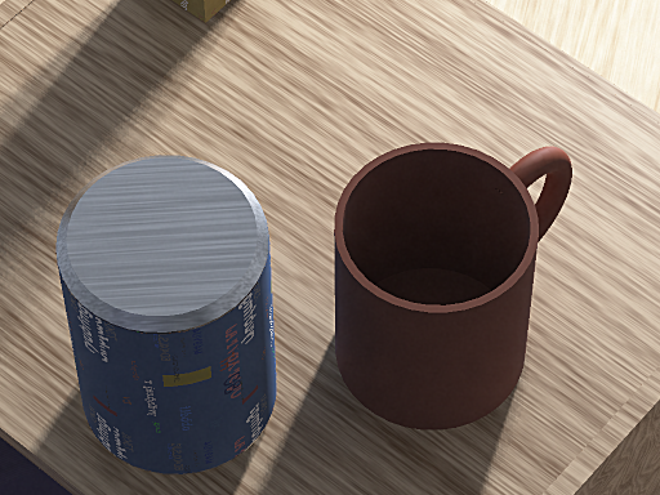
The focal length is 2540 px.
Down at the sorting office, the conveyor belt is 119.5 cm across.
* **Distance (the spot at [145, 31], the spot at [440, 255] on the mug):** 17.2 cm.
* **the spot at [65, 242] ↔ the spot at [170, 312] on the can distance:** 4.7 cm.
